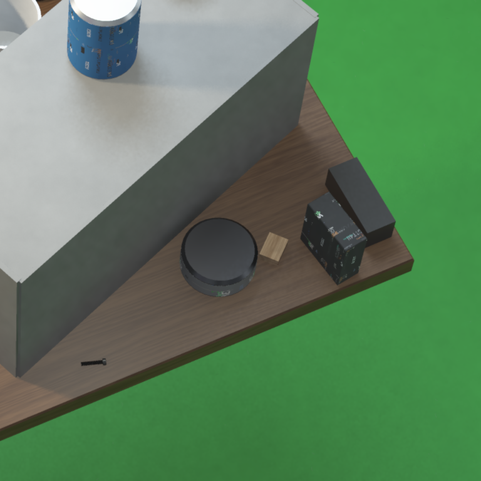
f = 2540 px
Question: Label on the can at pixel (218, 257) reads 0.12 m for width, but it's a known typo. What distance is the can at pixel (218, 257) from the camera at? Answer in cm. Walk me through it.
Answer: Physical span ~ 8.4 cm
Edge pixels: (180, 252), (256, 262)
Apparent span = sqrt((256 - 180)**2 + (262 - 252)**2) = 77 px
Depth = focal length * physical span / apparent span = 2540 * 8.4 / 77 = 277.1 cm
